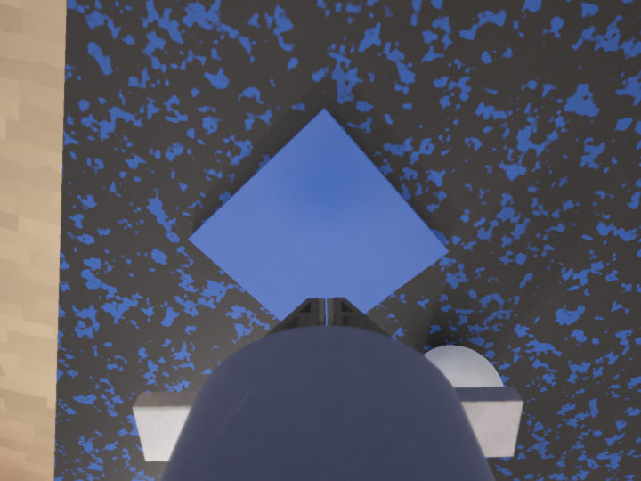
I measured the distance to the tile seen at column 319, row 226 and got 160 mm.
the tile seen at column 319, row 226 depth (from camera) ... 160 mm
